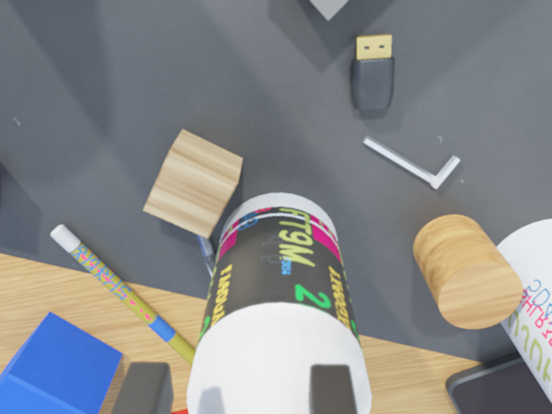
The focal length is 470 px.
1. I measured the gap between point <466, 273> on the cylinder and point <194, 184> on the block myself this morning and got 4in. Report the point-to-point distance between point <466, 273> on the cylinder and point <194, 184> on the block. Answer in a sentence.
As the crow flies, point <466, 273> on the cylinder to point <194, 184> on the block is 4in.
